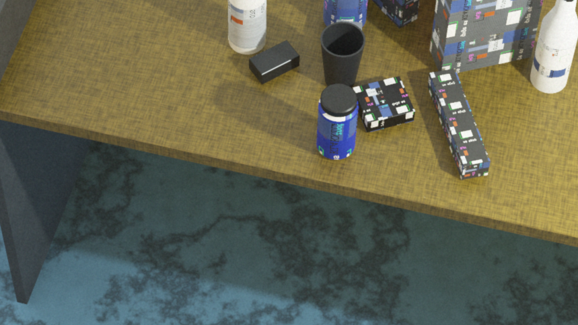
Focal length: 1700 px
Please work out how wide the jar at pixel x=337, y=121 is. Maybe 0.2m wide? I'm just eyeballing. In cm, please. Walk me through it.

Distance from the camera ≈ 259.4 cm
Edges: (317, 120), (357, 122)
Apparent span = √((357 − 317)² + (122 − 120)²) = 40 px
True span = distance from the camera × apparent span ÷ focal length = 259.4 × 40 ÷ 1700 = 6.1 cm
